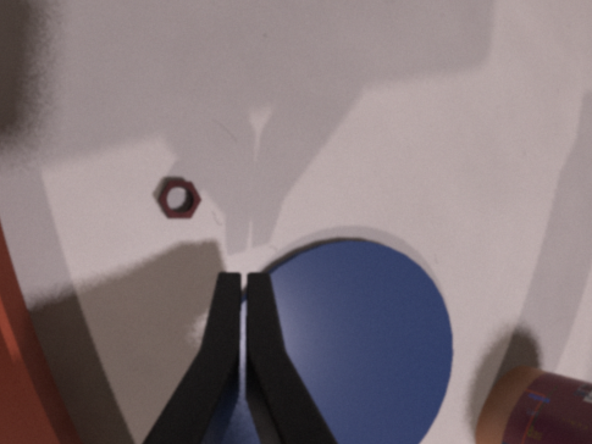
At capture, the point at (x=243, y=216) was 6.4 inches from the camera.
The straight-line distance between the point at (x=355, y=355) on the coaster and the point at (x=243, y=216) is 2.9 inches.
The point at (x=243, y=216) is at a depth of 6.4 inches.
